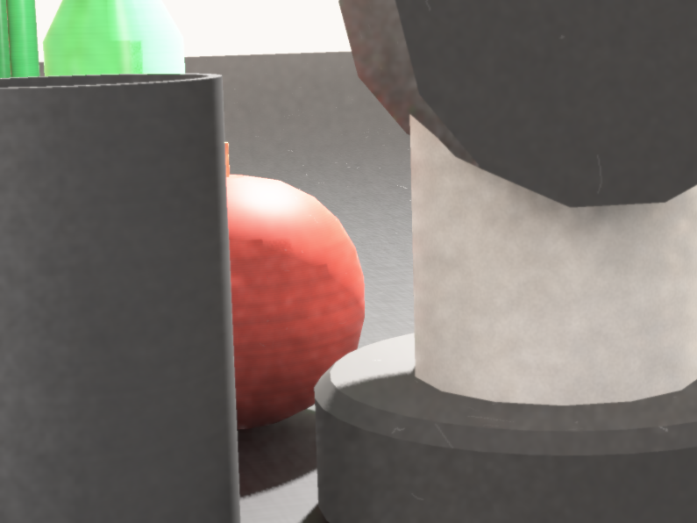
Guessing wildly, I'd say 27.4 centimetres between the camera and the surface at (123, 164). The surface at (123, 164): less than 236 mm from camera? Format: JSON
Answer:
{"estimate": false}
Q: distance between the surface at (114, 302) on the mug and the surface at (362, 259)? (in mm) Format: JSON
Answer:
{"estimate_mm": 442}
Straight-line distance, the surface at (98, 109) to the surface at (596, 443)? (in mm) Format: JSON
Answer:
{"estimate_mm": 122}
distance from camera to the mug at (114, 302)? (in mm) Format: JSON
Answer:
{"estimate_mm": 305}
